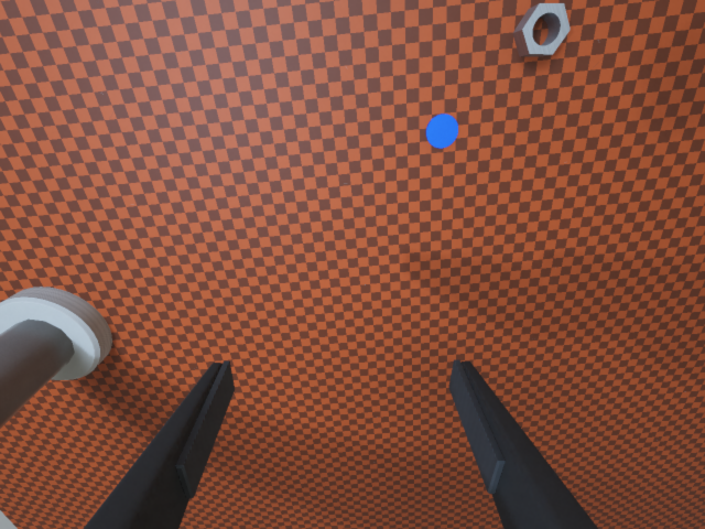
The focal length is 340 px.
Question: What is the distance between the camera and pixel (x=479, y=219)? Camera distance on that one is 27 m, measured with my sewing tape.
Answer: 27 m can't be right. It looks like about 27cm.

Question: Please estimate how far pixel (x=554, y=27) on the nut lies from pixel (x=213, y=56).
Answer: ~21.7cm

